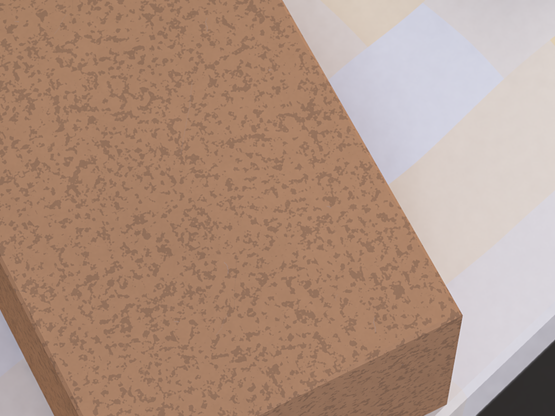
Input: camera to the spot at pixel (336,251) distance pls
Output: That's 0.63 m.
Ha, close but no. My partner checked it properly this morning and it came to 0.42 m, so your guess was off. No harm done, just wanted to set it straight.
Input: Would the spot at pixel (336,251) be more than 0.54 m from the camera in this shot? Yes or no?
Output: no
